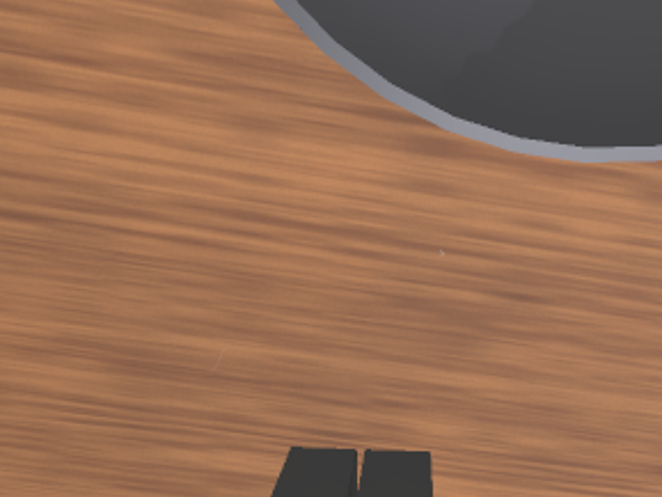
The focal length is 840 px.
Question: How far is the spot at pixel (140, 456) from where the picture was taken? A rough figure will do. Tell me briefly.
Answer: 26 centimeters from the camera.

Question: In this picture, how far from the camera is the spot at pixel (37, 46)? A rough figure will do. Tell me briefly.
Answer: Looks like 20 centimeters.

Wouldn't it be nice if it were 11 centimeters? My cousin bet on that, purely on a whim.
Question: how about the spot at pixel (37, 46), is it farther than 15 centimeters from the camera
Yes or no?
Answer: yes

